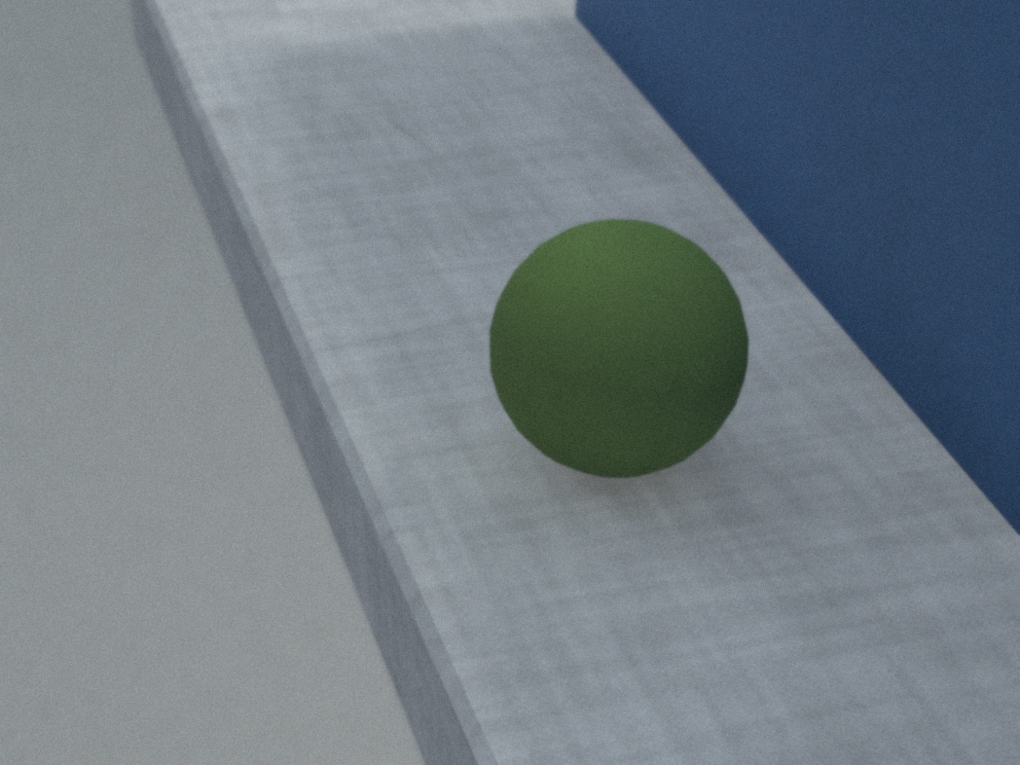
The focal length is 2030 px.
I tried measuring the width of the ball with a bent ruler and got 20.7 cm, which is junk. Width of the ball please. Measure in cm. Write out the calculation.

Depth ≈ 32.8 cm
Endpoints: (490, 348), (747, 348)
Span in the image = 747 - 490 = 257 px
Real span = depth * span in the image / focal length = 32.8 * 257 / 2030 = 4.2 cm
